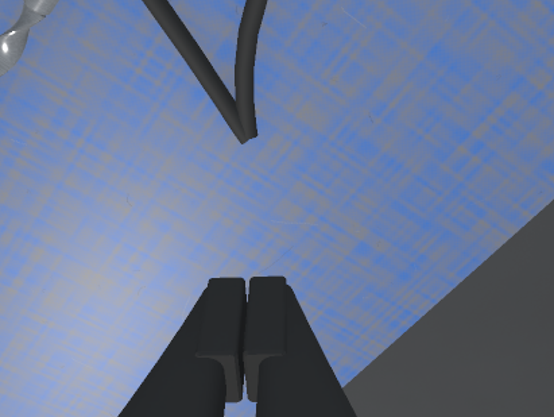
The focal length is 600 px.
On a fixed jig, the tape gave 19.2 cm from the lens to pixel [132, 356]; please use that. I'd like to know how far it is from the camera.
The camera is separated from pixel [132, 356] by 19.2 cm.

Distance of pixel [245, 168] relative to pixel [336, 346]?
Between pixel [336, 346] and pixel [245, 168], the distance is 7 cm.

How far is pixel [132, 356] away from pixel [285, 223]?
Taking depth into account, pixel [132, 356] and pixel [285, 223] are 7 cm apart.

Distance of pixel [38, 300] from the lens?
Pixel [38, 300] has a depth from the camera of 17.9 cm.

